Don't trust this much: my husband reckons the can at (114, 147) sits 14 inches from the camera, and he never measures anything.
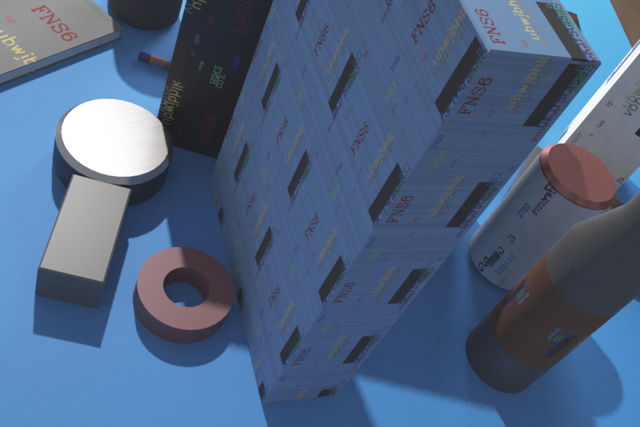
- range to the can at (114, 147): 22 inches.
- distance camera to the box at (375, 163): 14 inches.
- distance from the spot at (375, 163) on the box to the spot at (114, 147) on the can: 10 inches.
